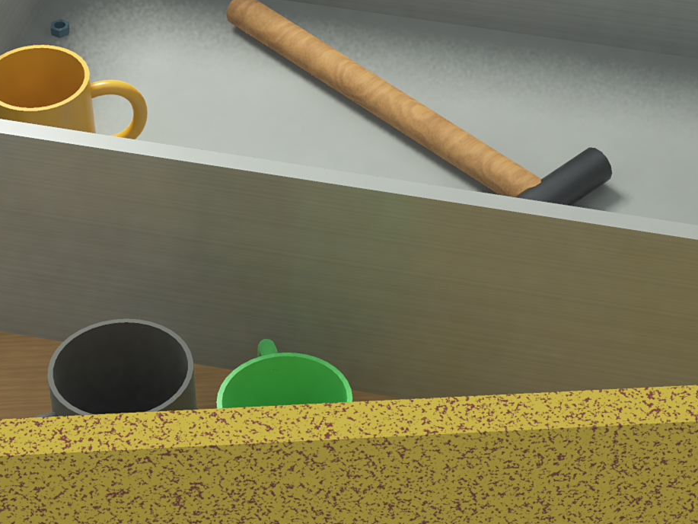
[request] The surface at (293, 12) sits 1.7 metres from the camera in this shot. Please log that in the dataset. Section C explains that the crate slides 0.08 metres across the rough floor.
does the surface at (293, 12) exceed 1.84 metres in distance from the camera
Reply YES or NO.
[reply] NO
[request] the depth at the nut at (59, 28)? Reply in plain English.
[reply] The camera sees the nut at (59, 28) at a depth of 1.68 metres.
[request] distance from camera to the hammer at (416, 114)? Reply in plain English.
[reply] The range from the camera to the hammer at (416, 114) is 1.58 metres.
